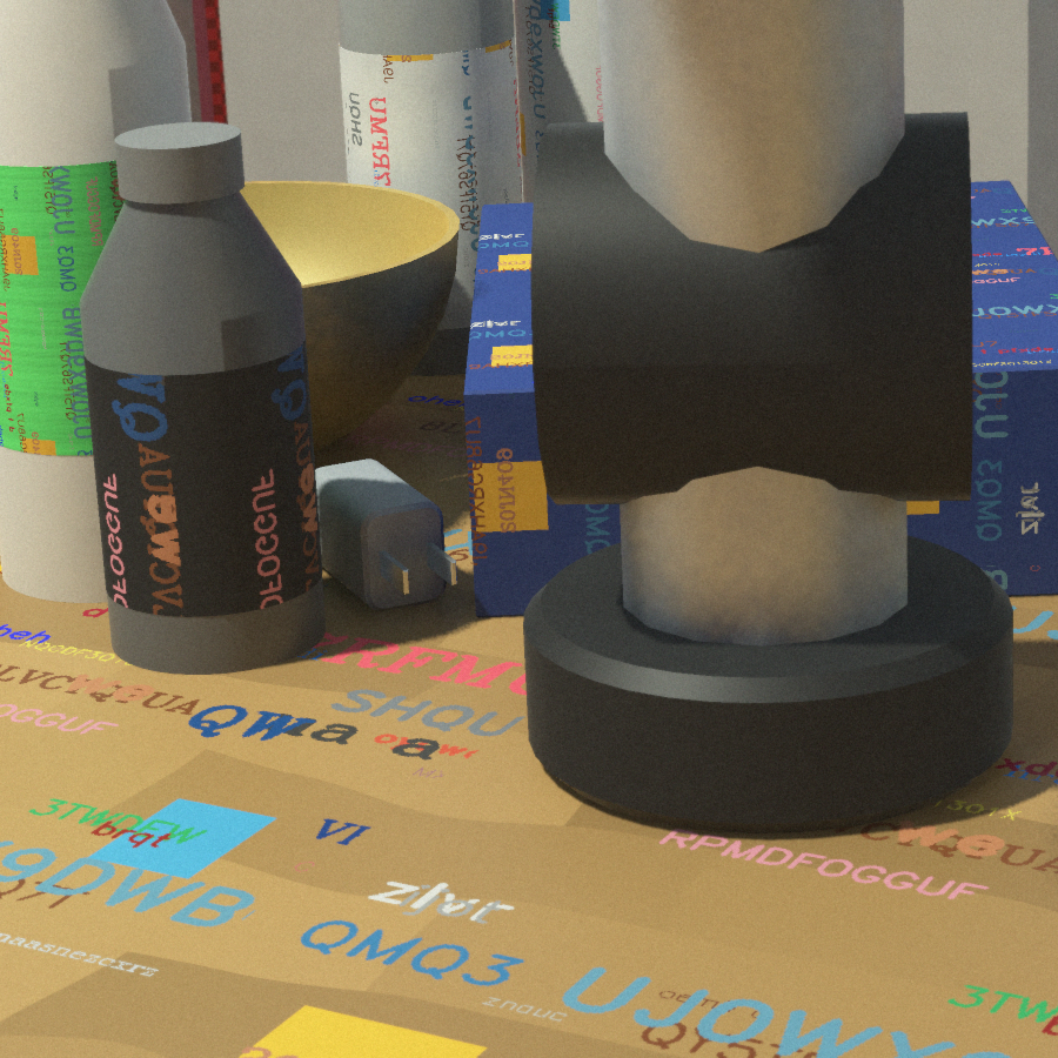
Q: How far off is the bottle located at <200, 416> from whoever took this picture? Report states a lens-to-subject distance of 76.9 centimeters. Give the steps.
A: Depth ≈ 76.9 cm (from the question)
There's nothing to calculate: the depth is 76.9 cm.
